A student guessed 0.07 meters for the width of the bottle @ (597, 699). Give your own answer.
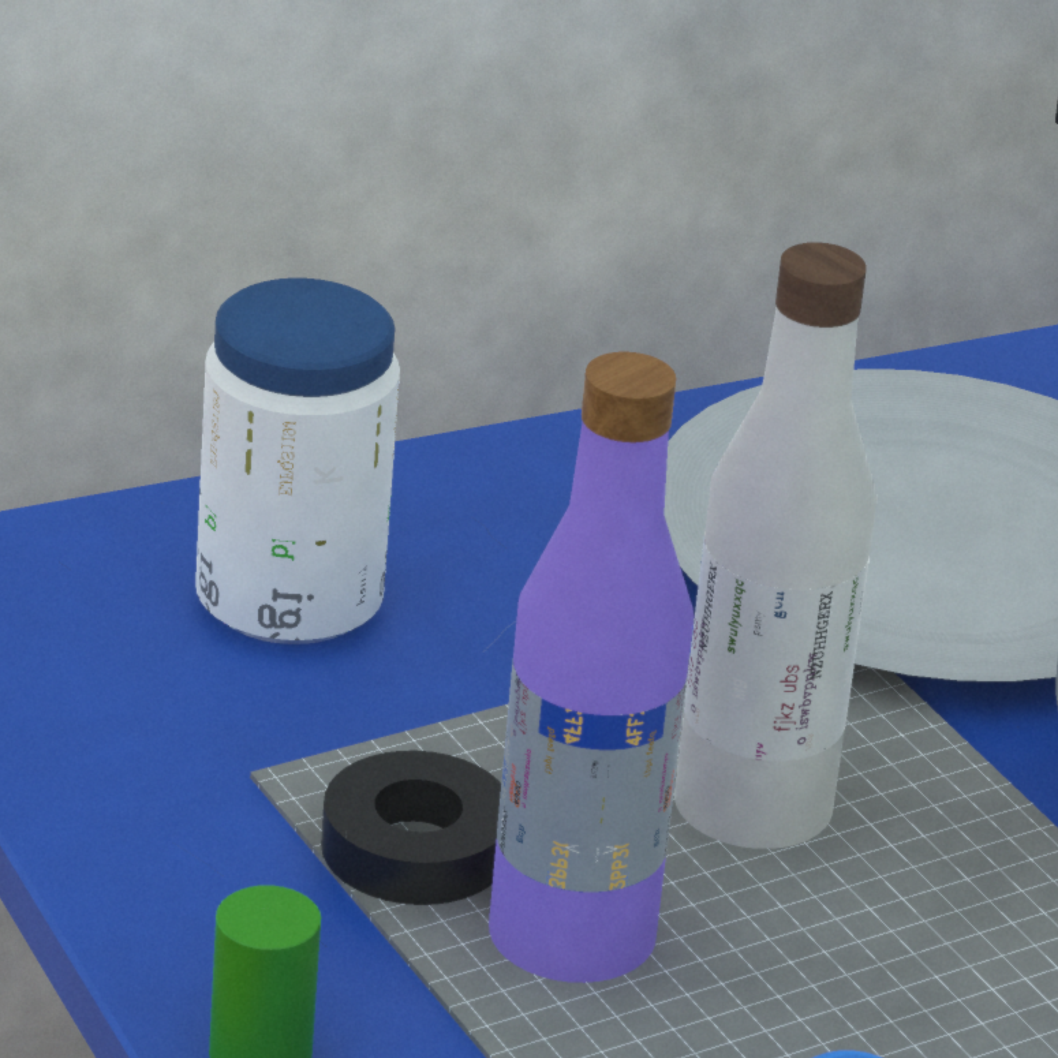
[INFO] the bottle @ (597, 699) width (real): 0.06 meters
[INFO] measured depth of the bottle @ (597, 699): 1.5 meters
